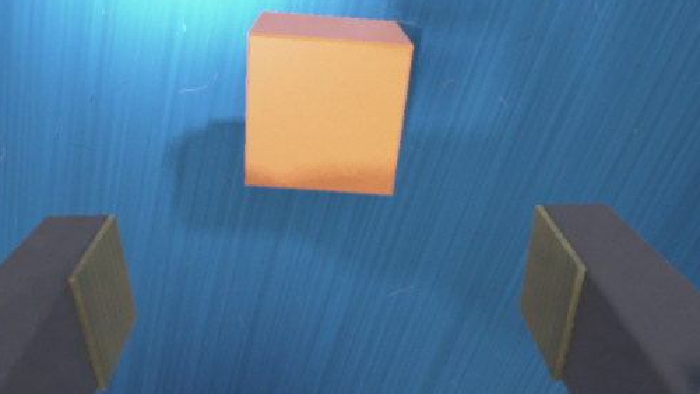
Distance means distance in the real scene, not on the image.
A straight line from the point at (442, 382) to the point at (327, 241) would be 6.3 cm long.
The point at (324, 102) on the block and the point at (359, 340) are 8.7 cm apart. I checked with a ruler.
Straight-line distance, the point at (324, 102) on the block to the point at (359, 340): 8.7 cm.
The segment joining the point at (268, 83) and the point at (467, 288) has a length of 8.9 cm.
